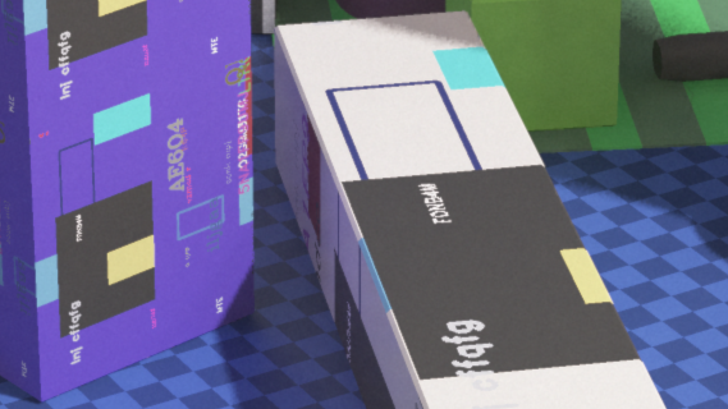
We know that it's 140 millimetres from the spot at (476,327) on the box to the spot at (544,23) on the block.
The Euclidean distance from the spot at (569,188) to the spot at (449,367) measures 135 millimetres.
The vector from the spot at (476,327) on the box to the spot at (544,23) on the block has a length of 140 millimetres.
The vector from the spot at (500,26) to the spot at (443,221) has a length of 99 millimetres.
